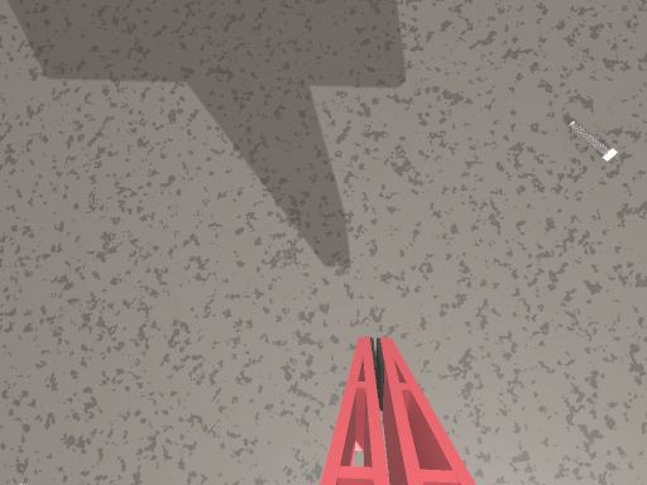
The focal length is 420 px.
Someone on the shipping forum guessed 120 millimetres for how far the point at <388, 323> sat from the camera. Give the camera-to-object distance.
Close to 167 millimetres.

